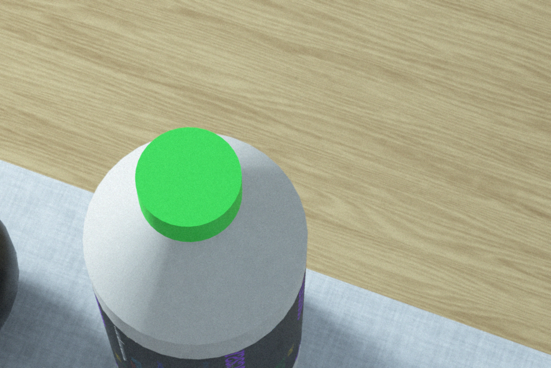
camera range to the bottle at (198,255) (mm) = 495
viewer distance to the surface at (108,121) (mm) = 1560
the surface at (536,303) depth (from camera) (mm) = 1499
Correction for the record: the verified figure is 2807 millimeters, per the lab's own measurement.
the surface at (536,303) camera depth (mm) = 2807
